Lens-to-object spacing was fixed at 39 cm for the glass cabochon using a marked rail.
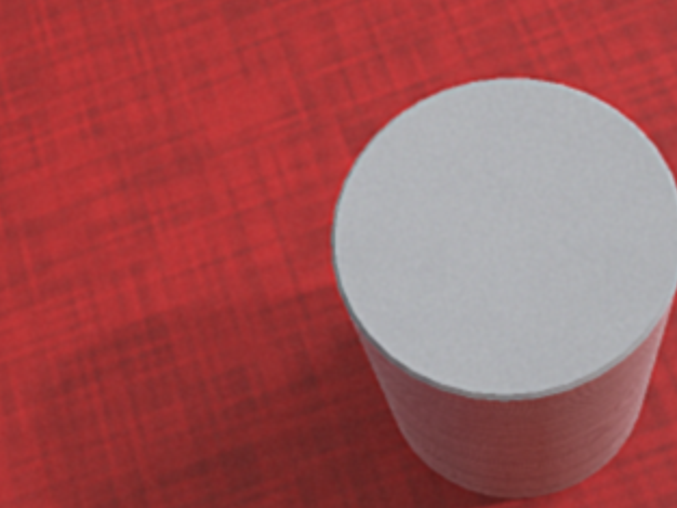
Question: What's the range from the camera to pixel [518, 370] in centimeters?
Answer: 15.2 cm

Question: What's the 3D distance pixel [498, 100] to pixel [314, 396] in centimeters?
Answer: 7.9 cm

